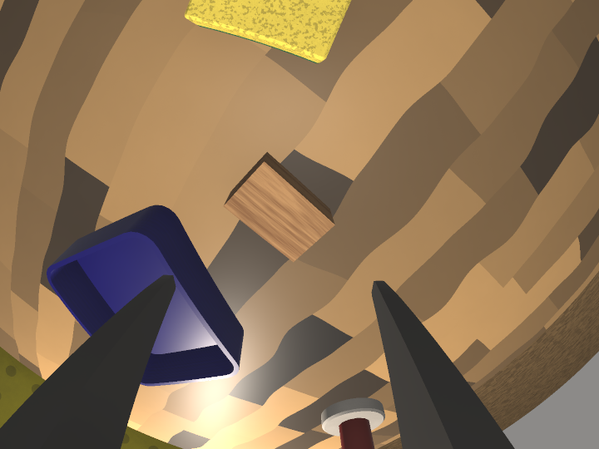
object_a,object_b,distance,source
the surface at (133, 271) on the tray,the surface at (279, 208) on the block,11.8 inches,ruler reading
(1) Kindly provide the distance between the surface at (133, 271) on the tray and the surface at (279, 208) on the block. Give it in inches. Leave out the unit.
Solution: 11.8
